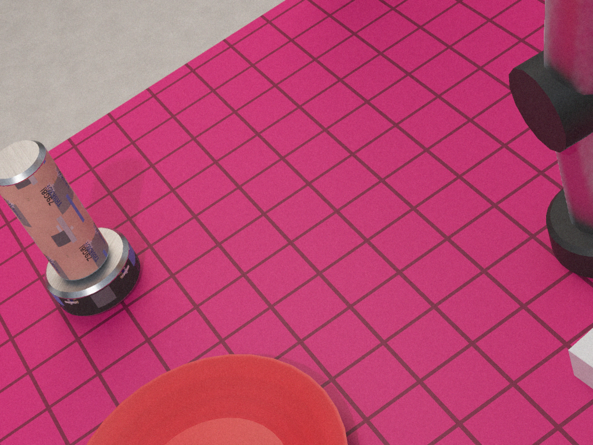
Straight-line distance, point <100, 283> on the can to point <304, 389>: 238 millimeters.
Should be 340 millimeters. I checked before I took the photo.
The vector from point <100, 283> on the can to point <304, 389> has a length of 340 millimeters.
